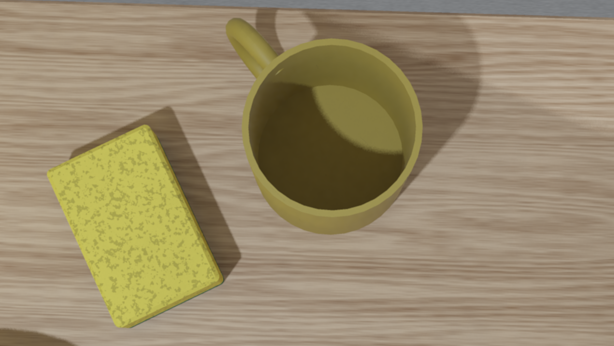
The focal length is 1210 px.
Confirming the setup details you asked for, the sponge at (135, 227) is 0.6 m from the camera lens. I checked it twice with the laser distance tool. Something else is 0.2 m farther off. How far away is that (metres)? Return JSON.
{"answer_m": 0.8}
